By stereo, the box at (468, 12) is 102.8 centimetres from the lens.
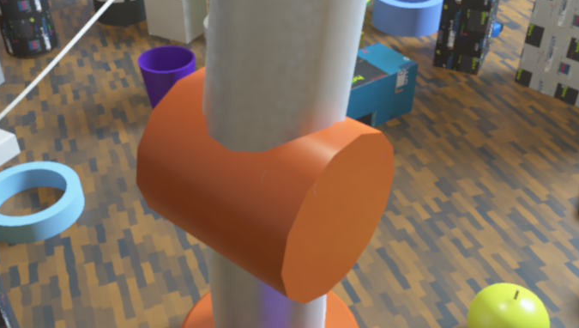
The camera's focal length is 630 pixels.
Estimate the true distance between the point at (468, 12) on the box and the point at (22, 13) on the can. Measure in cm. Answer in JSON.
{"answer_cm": 74.5}

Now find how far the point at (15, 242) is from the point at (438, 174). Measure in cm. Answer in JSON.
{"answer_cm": 54.8}

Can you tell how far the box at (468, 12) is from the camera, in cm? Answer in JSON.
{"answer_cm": 102.8}

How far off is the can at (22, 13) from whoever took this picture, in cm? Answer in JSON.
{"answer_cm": 106.8}

